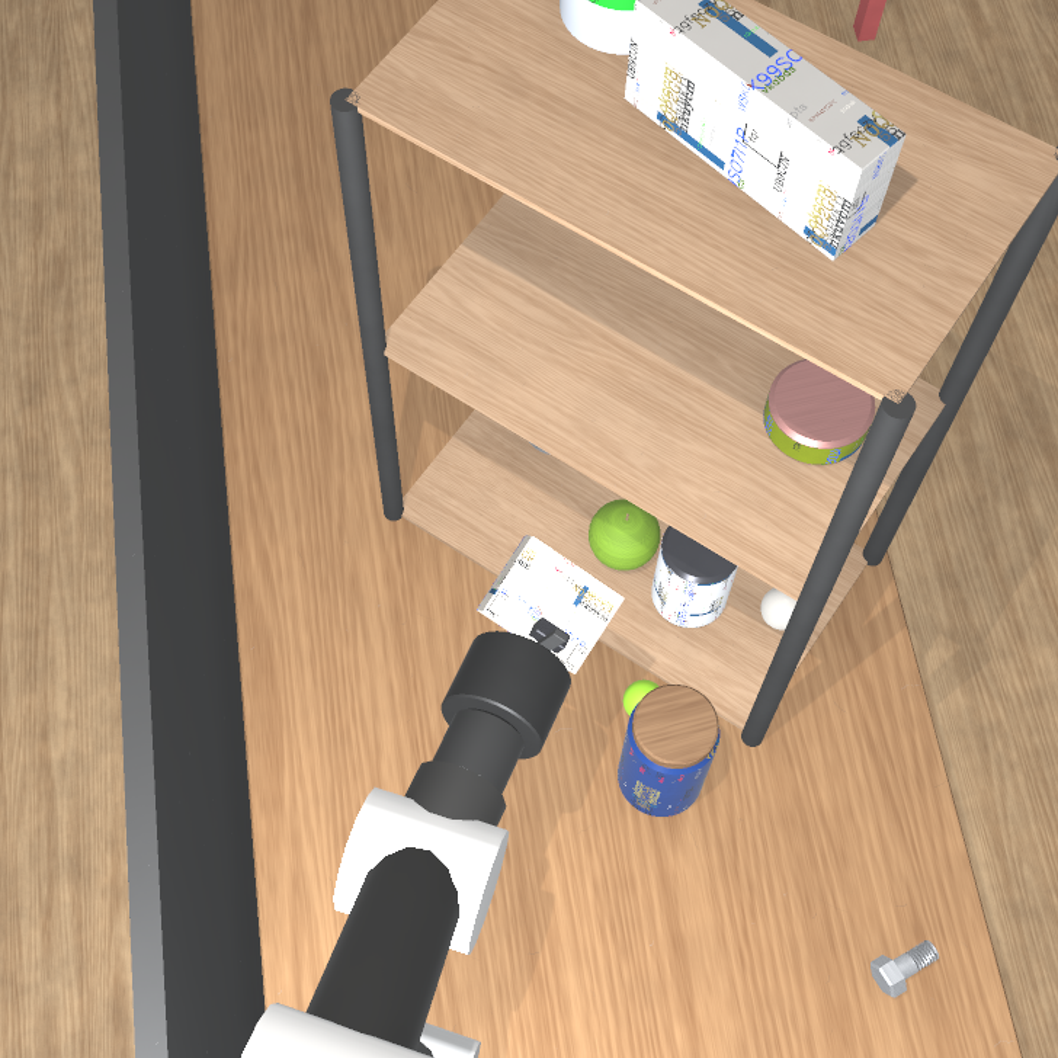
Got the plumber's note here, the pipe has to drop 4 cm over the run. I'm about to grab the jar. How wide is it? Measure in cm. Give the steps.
Depth: about 136.5 cm
Edge pixels: (625, 736), (709, 764)
Apparent size = sqrt((709 - 625)^2 + (764 - 736)^2) = 89 px
Focal length: about 1600 px
True size = depth * apparent size / focal length = 136.5 * 89 / 1600 = 7.6 cm
